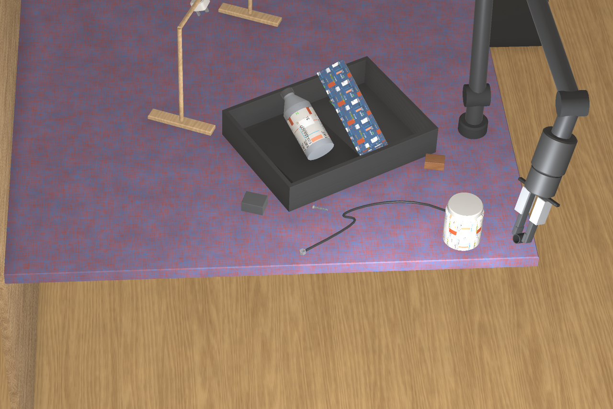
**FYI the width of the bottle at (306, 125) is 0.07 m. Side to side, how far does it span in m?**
0.07 m

